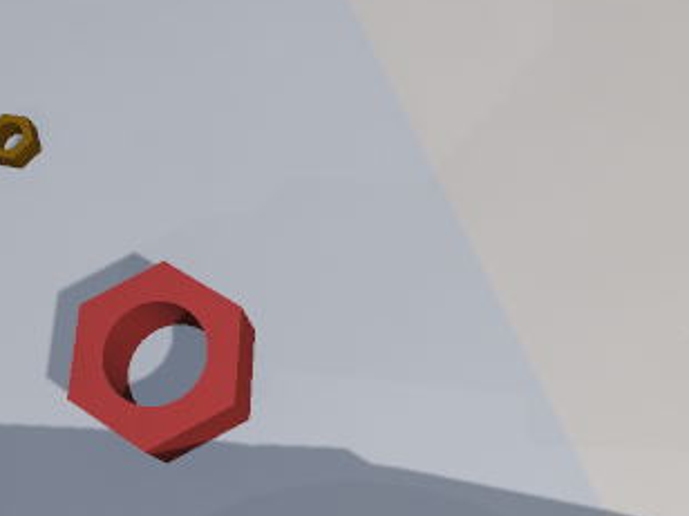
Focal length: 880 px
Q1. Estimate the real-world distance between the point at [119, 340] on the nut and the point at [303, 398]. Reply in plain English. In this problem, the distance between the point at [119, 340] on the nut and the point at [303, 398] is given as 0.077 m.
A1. Using the given value, 0.077 m.

